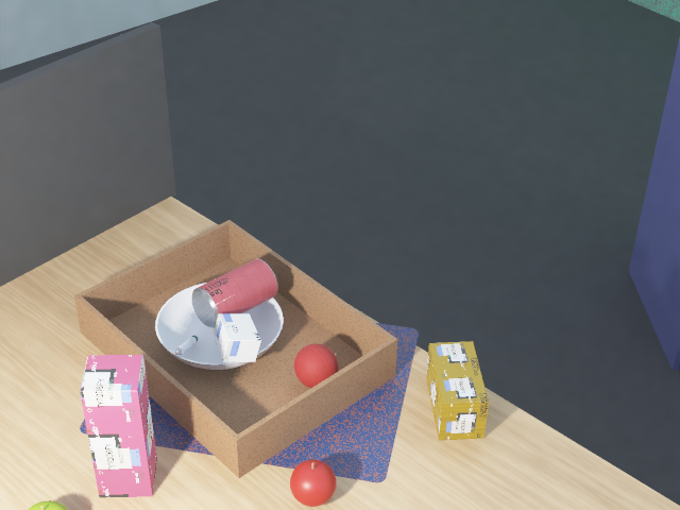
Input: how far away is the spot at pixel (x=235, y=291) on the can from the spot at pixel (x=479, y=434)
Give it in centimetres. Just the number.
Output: 42
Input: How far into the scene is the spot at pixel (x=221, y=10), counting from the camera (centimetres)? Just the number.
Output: 429
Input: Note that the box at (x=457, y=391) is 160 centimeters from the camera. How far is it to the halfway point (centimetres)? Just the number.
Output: 80
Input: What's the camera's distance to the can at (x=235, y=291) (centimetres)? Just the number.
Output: 172
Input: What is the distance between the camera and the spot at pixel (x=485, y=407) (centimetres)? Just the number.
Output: 159
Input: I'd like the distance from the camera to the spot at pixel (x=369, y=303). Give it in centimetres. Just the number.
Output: 302
